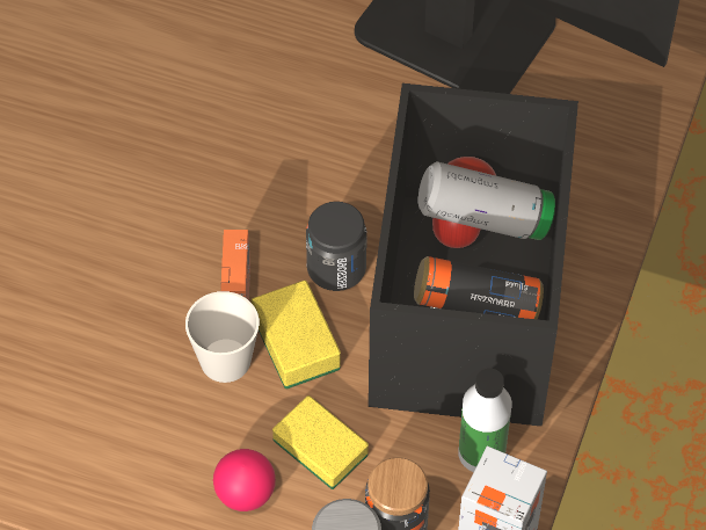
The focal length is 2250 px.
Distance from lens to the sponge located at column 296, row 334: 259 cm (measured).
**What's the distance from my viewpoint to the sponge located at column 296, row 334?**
259 cm

